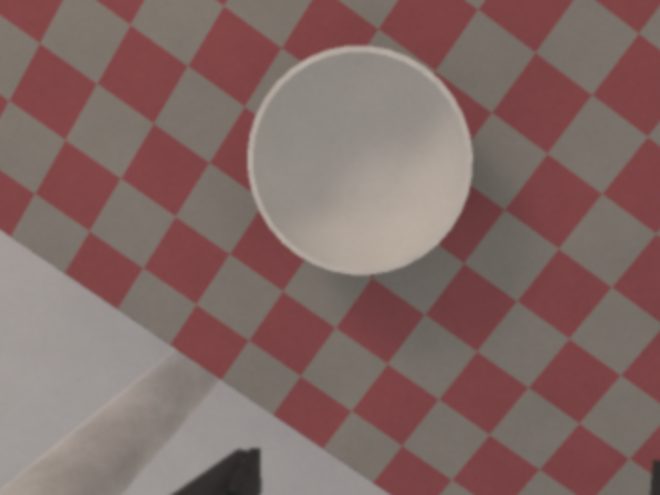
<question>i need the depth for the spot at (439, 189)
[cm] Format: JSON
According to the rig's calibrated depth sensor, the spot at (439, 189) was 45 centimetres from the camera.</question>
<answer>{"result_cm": 45}</answer>
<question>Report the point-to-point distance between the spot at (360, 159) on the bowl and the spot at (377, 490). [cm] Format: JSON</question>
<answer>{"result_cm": 163}</answer>
